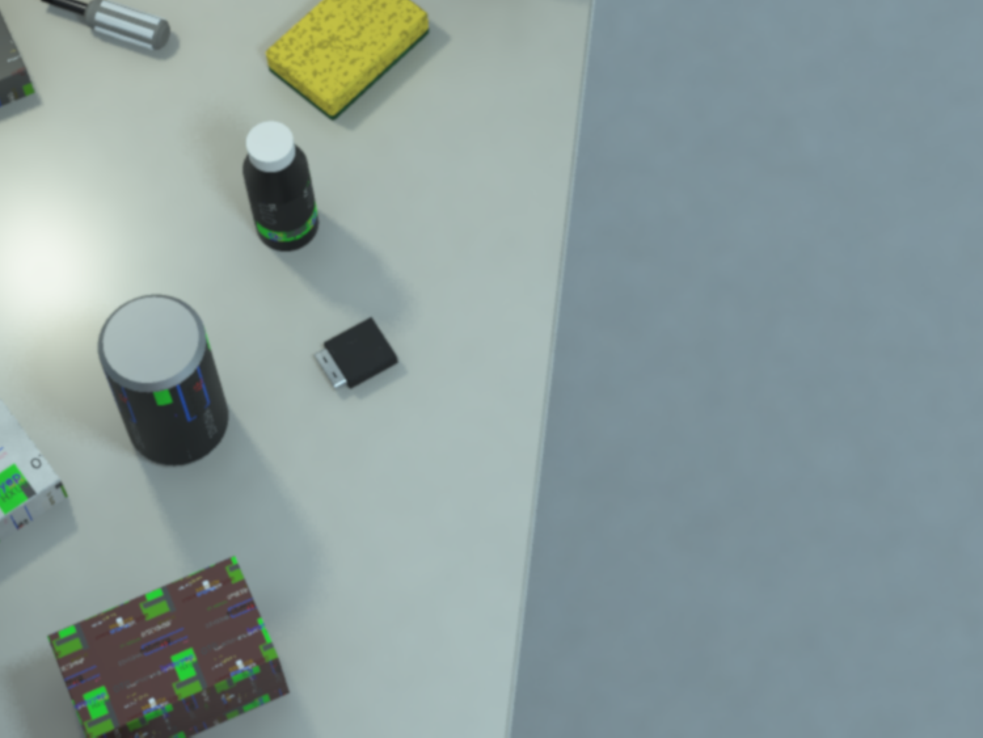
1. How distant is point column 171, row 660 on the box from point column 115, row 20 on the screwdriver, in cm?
49 cm.
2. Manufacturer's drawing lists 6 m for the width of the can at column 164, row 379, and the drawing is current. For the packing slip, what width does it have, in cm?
6 m can't be right. It looks like about 6 cm.
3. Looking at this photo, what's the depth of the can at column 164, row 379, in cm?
158 cm.
